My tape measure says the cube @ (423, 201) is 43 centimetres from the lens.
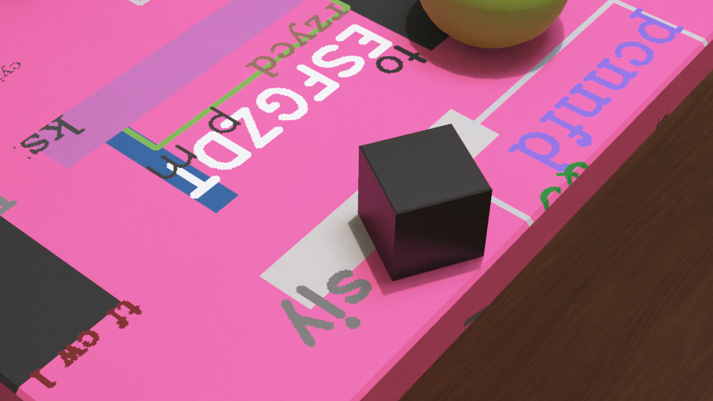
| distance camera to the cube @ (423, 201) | 43 centimetres |
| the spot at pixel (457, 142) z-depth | 45 centimetres |
